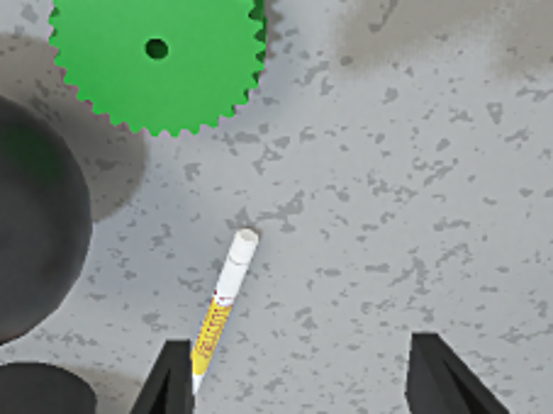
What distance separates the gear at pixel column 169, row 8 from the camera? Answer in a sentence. It's 152 millimeters away.
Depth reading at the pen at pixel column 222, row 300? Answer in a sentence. Its depth is about 227 millimeters.
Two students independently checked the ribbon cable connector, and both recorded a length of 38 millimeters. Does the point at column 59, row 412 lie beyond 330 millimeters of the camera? no
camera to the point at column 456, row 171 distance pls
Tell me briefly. 199 millimeters from the camera.
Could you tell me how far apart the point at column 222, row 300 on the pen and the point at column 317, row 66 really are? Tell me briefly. Roughly 88 millimeters in a straight line.
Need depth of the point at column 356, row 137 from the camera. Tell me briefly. 192 millimeters, roughly.
